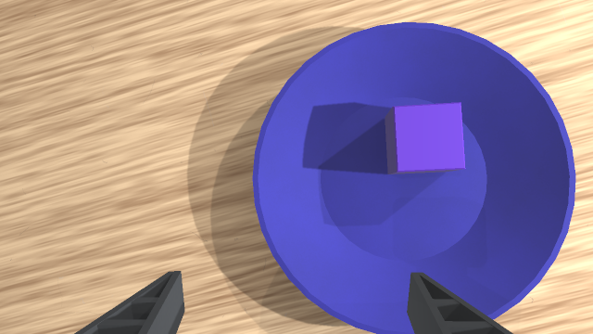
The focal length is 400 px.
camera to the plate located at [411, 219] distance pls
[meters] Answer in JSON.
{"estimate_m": 0.229}
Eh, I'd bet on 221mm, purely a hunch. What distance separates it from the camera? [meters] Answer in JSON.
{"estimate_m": 0.229}
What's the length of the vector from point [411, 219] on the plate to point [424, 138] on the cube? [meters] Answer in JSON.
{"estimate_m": 0.053}
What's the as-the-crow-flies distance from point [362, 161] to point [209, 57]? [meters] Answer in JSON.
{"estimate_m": 0.113}
